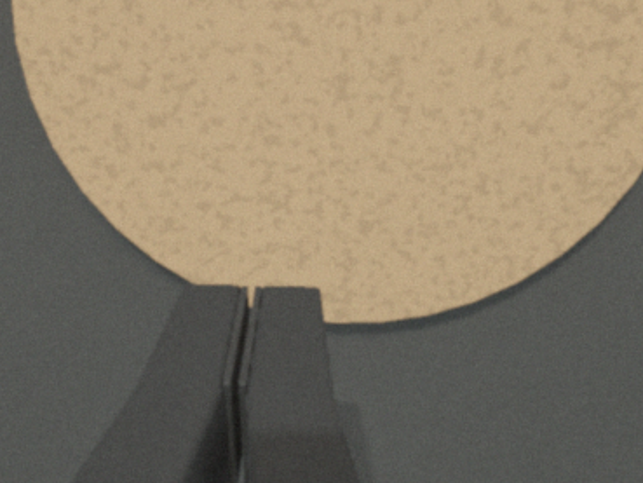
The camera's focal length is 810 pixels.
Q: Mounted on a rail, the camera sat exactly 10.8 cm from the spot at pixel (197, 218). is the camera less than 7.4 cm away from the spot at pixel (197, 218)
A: nope
